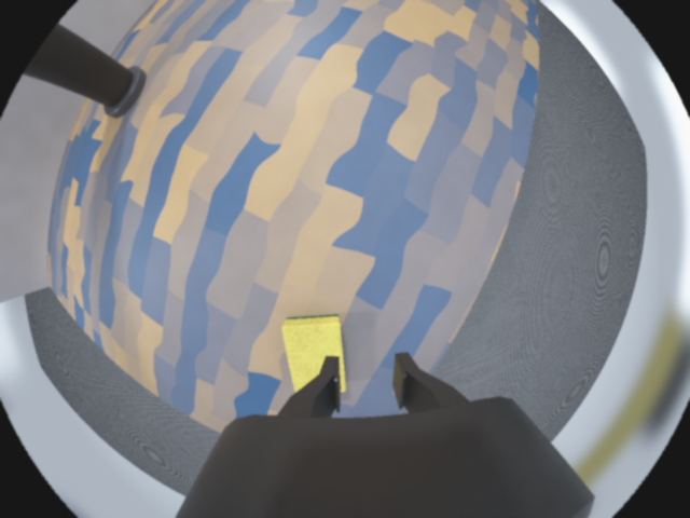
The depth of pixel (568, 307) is 134.2 centimetres.
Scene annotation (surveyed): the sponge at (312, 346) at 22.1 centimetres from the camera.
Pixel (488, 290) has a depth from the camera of 124.6 centimetres.
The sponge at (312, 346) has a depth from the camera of 22.1 centimetres.
